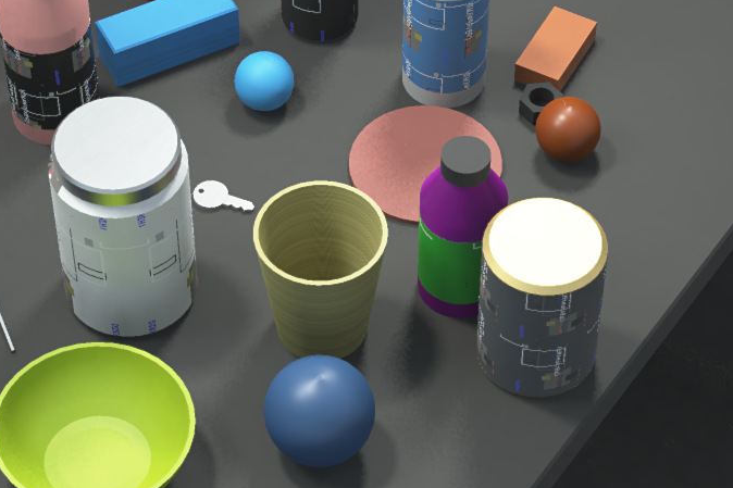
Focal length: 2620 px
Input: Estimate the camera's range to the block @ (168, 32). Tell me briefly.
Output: Around 1.76 m.
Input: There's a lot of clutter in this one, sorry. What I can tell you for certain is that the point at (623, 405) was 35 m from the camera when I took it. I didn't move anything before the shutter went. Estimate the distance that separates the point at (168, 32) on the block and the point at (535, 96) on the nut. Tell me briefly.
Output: Close to 0.25 m.
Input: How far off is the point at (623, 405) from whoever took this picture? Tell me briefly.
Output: About 2.45 m, going by the photo. Is 35 m a typo?
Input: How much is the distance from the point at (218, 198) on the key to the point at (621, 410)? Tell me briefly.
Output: They're about 0.84 m apart.
